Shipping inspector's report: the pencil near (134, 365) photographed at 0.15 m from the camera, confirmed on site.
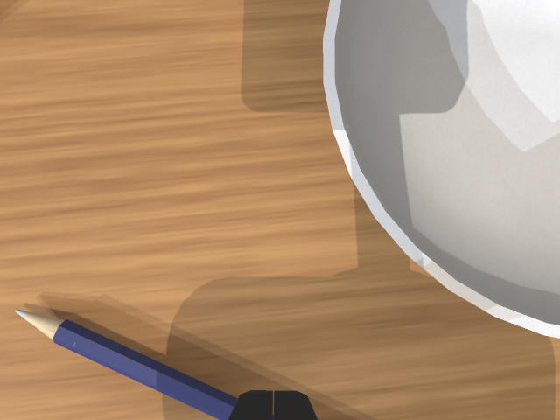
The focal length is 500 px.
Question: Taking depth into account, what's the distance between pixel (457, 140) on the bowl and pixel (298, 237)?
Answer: I get 0.062 m.

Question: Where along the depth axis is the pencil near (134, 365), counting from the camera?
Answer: The camera is 0.15 m from the pencil near (134, 365).

